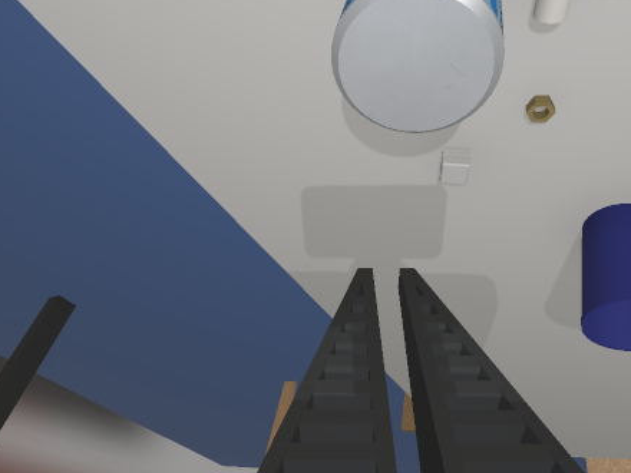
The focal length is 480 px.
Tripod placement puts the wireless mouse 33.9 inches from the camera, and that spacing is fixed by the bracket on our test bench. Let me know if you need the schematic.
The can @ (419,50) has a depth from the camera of 7.8 inches.
